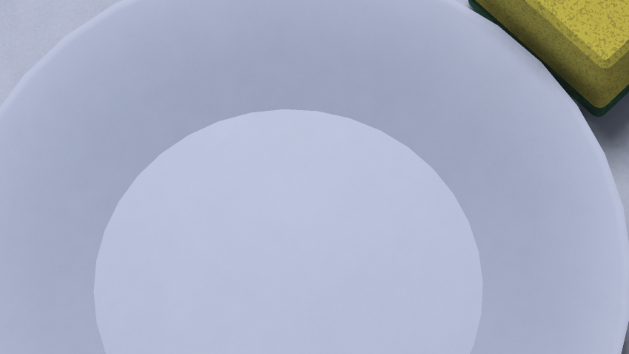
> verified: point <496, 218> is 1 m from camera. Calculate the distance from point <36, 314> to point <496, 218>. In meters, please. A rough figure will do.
0.1 m.
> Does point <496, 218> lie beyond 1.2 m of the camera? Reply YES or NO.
NO.
